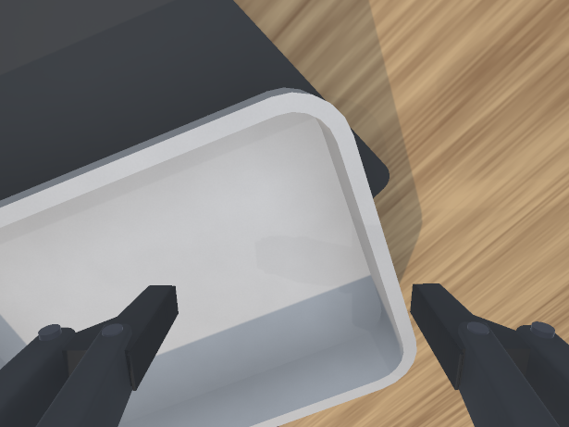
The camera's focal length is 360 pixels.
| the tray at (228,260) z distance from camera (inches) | 7.6 |
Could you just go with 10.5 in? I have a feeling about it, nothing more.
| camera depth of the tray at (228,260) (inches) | 7.6 |
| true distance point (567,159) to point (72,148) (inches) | 10 |
